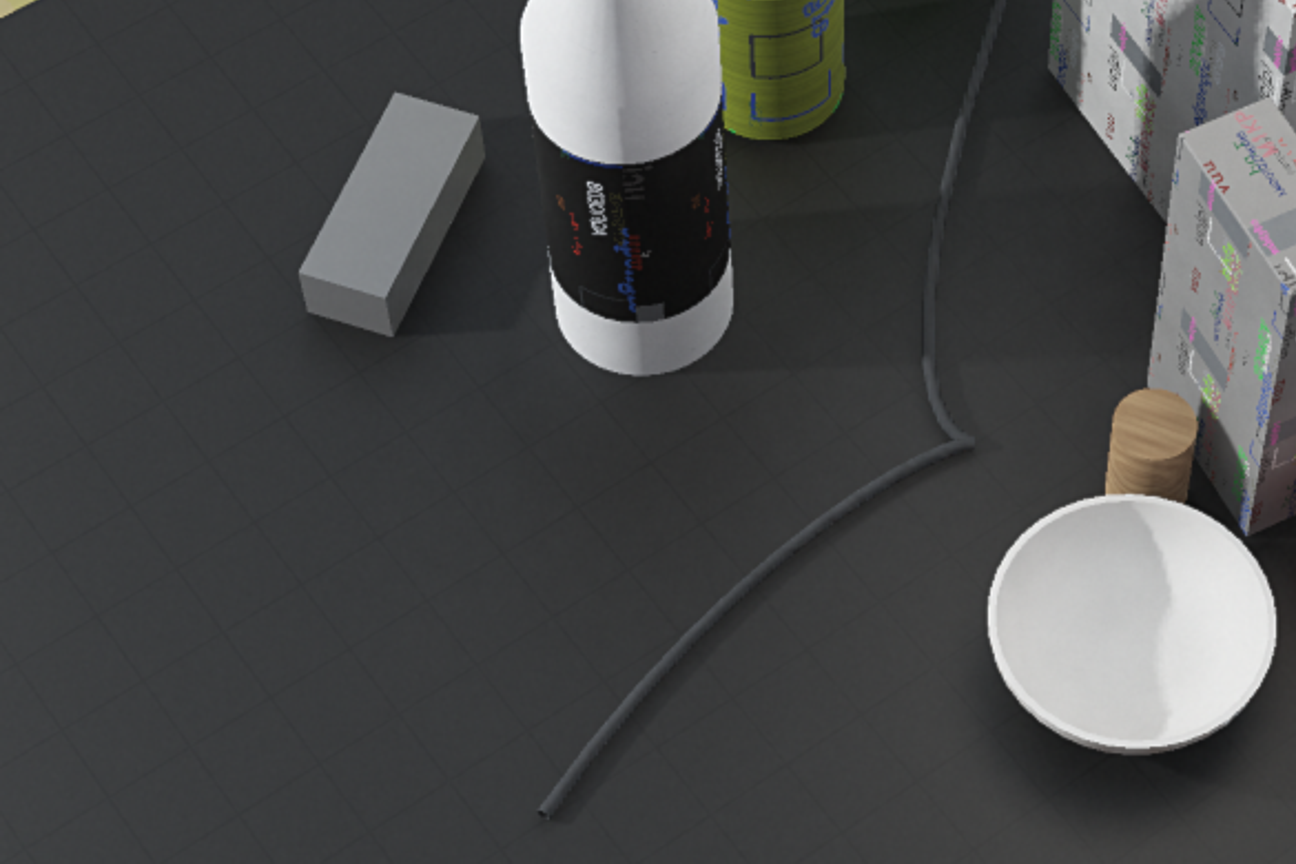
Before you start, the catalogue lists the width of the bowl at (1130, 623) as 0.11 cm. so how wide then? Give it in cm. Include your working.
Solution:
0.11 cm can't be right, so I'll go by the picture.
Depth ≈ 137.9 cm
Edge pixels: (989, 624), (1274, 624)
Size in pixels = 1274 - 989 = 285 px
Focal length ≈ 3480 px
Physical size = depth * size in pixels / focal length = 137.9 * 285 / 3480 = 11.3 cm
